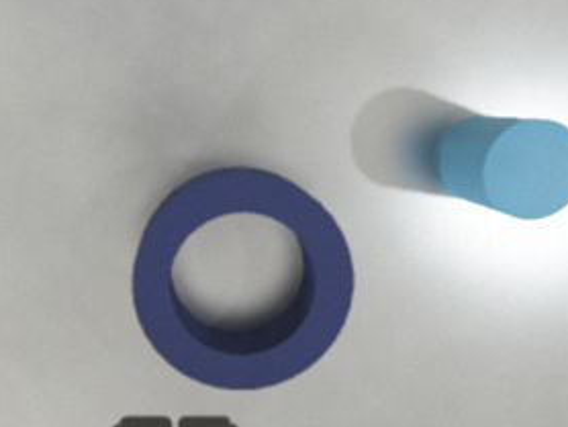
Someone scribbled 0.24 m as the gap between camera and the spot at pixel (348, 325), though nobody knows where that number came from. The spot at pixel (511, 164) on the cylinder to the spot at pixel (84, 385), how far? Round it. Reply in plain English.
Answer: From the spot at pixel (511, 164) on the cylinder to the spot at pixel (84, 385) it is 0.26 m.
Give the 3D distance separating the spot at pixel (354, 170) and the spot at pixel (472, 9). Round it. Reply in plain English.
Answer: The segment joining the spot at pixel (354, 170) and the spot at pixel (472, 9) has a length of 0.1 m.
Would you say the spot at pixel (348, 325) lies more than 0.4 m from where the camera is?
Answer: Yes.
